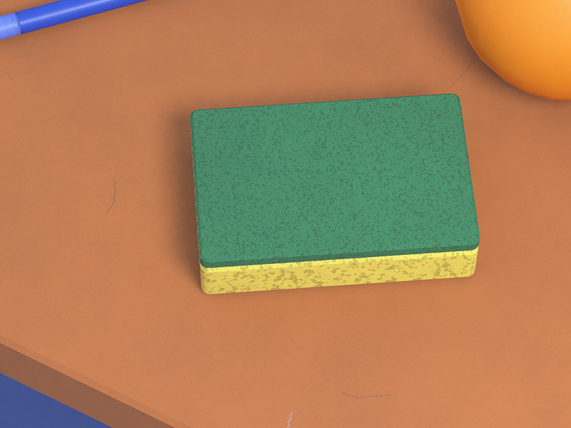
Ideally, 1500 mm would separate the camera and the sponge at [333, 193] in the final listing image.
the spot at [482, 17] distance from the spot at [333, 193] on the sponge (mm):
83
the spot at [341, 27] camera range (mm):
845
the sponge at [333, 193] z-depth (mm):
777
